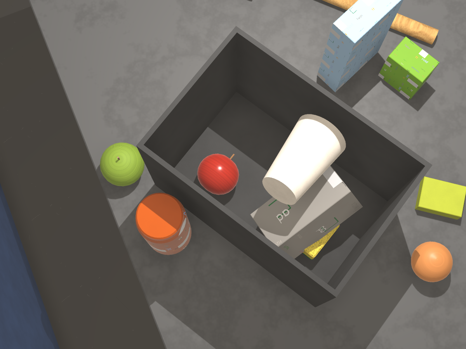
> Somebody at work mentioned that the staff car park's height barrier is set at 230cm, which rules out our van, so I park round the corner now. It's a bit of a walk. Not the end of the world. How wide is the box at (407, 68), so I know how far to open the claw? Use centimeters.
Approximately 6.5cm.
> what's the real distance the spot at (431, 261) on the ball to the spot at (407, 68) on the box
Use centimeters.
roughly 28.3cm
